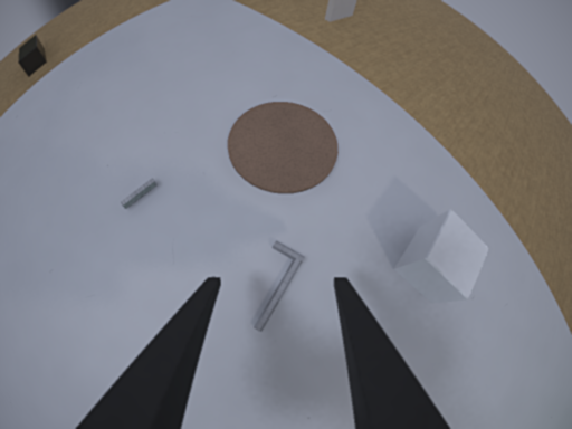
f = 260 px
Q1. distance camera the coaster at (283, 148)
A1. ~22.7cm

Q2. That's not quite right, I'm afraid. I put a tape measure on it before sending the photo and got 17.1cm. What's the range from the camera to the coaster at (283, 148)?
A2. 17.1cm

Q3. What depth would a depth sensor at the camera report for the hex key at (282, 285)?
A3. ~14cm

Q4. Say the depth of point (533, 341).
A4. ~13.8cm

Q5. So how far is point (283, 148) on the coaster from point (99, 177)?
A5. ~13.5cm

